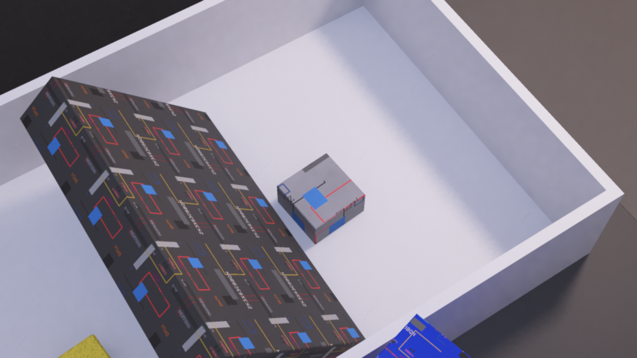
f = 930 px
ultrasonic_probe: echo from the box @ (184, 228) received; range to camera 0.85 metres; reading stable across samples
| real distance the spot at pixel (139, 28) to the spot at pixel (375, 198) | 0.719 metres |
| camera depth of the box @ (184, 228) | 0.85 metres |
